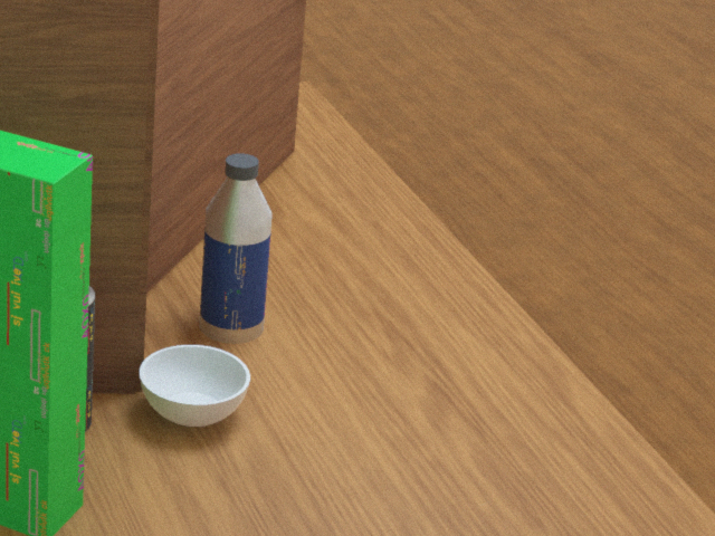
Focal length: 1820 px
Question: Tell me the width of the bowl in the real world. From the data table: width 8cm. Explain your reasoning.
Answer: Physical size = 8.0 cm (as stated)
There's nothing to calculate: the width is 8.0 cm.
